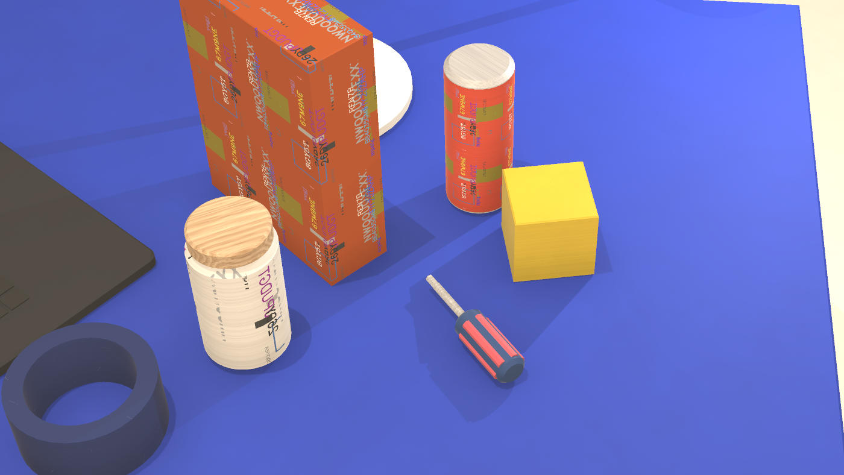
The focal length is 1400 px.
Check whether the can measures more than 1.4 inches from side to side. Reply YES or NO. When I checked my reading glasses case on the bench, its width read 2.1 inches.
YES
